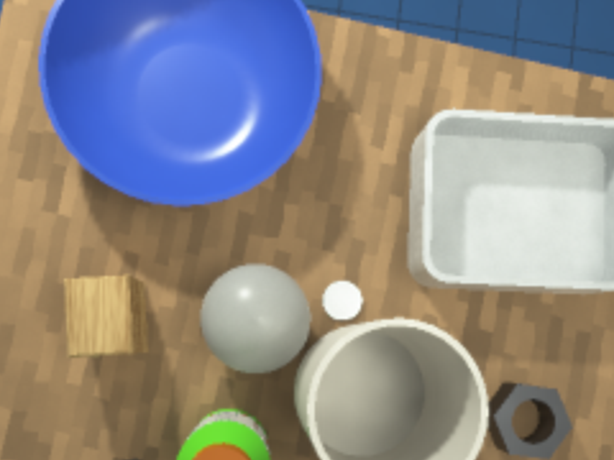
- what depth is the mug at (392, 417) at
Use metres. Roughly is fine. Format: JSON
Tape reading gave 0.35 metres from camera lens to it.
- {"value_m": 0.35}
